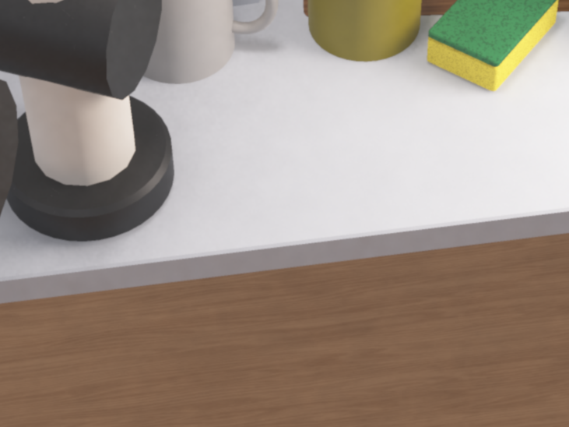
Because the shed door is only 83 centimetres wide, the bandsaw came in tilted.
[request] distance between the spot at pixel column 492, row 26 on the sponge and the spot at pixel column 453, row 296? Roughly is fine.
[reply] The distance is about 91 centimetres.
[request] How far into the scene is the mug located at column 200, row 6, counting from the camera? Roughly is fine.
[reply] That's 131 centimetres.
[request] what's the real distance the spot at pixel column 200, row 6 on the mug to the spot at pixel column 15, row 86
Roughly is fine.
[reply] Estimated: 17 centimetres.
